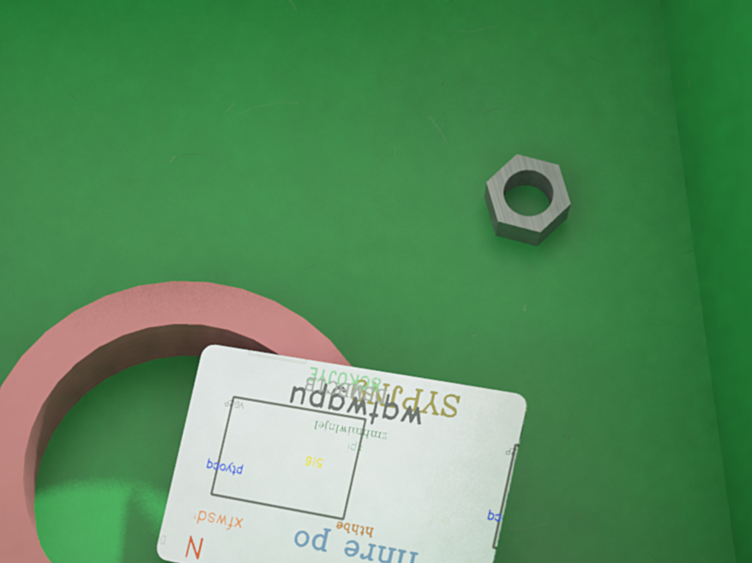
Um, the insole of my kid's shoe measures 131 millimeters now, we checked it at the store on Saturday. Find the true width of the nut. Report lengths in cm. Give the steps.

Depth ≈ 65.5 cm
Endpoints: (485, 189), (568, 211)
Span in pixels = sqrt((568 - 485)^2 + (211 - 189)^2) = 86 px
Focal length ≈ 2570 px
True span = depth * span in pixels / focal length = 65.5 * 86 / 2570 = 2.2 cm
